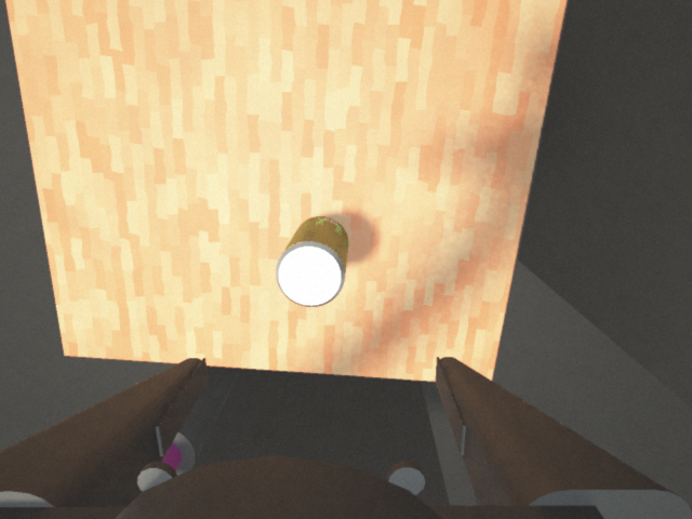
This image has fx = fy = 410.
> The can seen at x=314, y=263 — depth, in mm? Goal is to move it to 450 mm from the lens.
384 mm.
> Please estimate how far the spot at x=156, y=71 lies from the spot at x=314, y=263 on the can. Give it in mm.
280 mm.
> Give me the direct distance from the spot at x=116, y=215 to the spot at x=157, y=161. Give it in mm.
87 mm.
